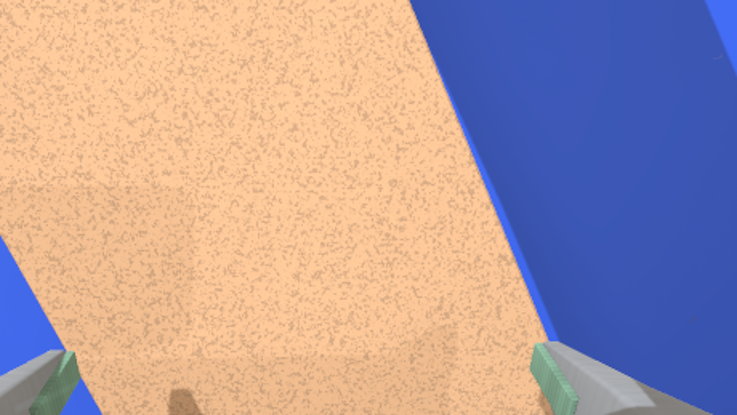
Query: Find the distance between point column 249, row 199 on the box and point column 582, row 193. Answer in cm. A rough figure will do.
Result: Approximately 12 cm
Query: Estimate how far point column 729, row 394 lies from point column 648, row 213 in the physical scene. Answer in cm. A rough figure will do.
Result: Approximately 8 cm
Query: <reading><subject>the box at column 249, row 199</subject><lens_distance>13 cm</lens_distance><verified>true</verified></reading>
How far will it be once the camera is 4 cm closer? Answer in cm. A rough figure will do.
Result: 9 cm
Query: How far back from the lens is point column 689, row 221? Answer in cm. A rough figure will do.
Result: Approximately 18 cm
